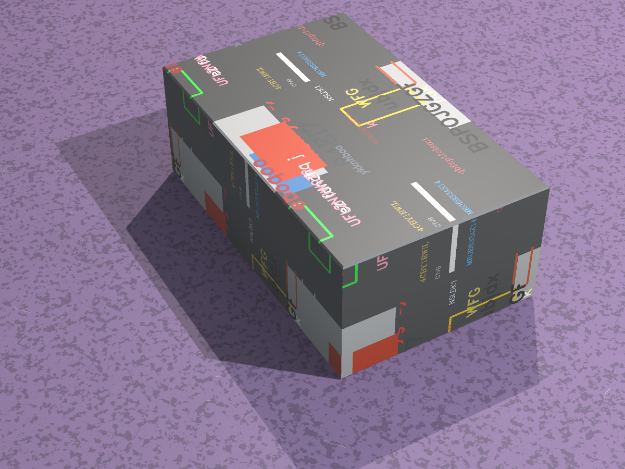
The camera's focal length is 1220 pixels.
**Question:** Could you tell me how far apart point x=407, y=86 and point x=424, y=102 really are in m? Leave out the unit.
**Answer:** 0.015

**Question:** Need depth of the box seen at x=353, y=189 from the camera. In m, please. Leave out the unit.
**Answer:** 0.506

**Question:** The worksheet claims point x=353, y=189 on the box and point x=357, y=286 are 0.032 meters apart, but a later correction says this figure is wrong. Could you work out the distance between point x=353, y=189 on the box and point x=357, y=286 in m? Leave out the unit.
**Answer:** 0.047

